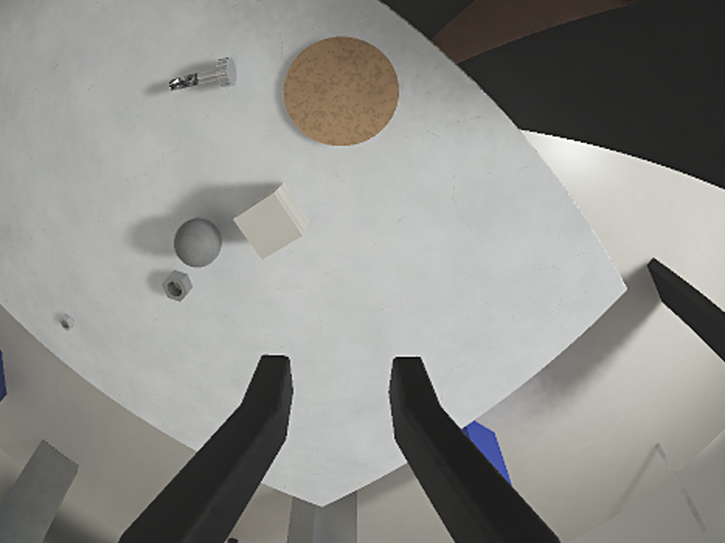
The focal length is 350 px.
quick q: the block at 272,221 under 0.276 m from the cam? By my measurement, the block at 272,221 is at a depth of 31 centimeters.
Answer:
no
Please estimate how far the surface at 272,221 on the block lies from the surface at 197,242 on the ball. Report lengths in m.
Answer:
0.083 m
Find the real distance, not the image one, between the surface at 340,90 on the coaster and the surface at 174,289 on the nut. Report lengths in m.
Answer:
0.305 m
